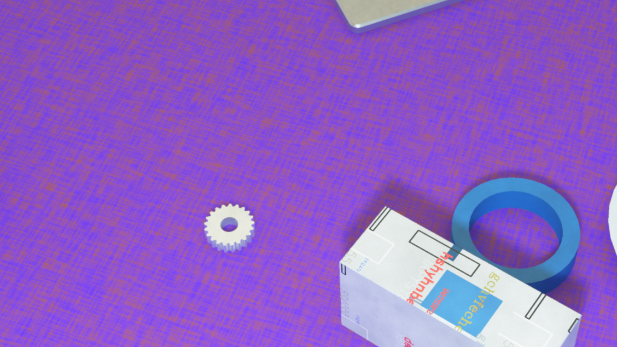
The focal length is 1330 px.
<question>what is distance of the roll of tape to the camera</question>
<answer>43.6 in</answer>
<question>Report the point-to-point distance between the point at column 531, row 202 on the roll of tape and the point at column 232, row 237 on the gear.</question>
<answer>9.9 in</answer>
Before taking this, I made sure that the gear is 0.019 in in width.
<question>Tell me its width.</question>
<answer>I think there's been a mix-up: it looks like 1.6 in, not 0.019 in.</answer>
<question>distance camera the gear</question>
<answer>43.1 in</answer>
